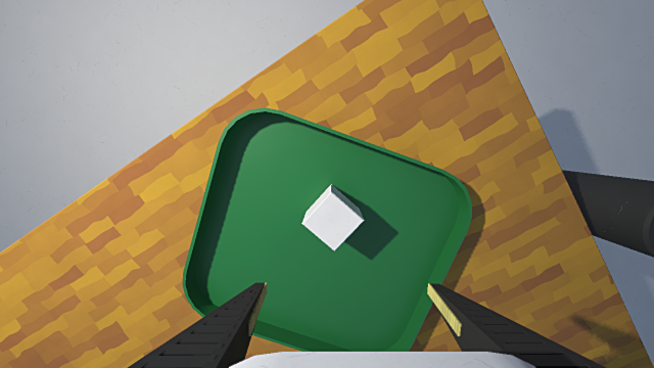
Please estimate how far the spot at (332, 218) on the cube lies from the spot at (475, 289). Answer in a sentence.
The distance is about 220 mm.
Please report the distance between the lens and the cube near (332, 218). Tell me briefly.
Somewhere near 245 mm.
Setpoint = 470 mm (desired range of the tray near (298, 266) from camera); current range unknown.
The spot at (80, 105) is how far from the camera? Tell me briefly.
Roughly 924 mm from the viewpoint.
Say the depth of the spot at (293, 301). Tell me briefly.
Roughly 312 mm.
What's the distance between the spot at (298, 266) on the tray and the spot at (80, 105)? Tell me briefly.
Somewhere around 1178 mm.
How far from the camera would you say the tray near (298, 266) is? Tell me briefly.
Roughly 303 mm.
